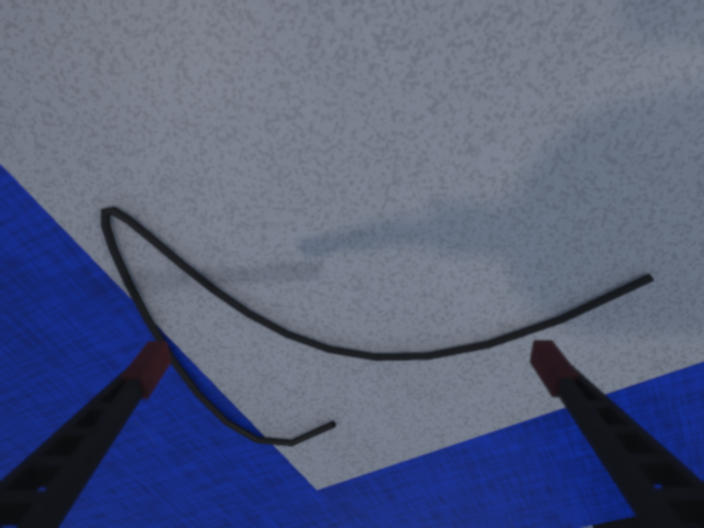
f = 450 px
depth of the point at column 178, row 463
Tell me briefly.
Roughly 10.7 in from the viewpoint.
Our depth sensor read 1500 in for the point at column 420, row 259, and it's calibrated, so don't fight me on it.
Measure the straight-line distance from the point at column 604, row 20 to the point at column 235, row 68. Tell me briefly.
roughly 4.9 in
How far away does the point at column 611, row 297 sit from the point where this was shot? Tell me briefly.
Estimated at 7.7 in.
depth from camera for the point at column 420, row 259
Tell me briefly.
1500 in can't be right. It looks like about 7.6 in.
